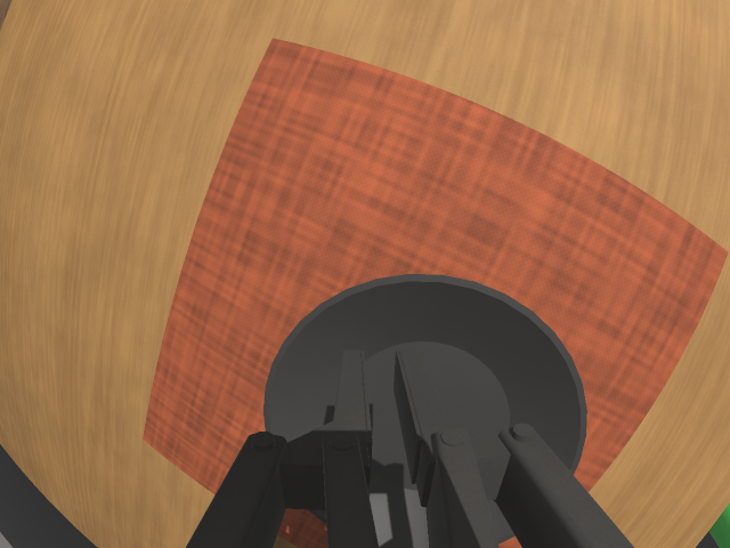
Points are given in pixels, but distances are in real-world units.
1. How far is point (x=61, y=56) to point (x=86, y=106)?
Just about 83 mm.
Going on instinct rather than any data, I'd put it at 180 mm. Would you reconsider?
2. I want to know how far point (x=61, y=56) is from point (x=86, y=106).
Around 83 mm.
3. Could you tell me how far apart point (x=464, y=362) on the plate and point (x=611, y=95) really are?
Approximately 145 mm.
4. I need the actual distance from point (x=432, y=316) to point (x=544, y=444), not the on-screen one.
101 mm
